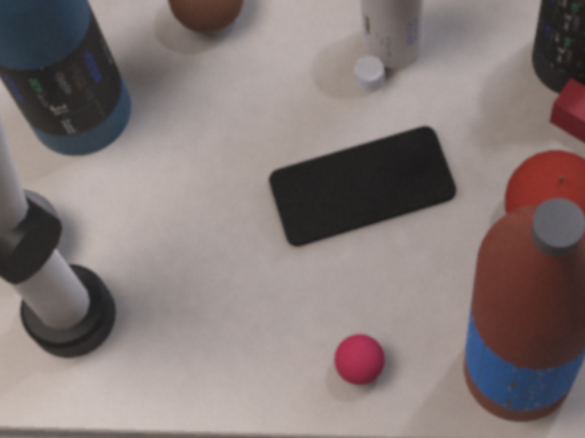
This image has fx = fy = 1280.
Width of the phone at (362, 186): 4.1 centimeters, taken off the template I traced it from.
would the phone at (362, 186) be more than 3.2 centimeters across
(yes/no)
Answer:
Yes.
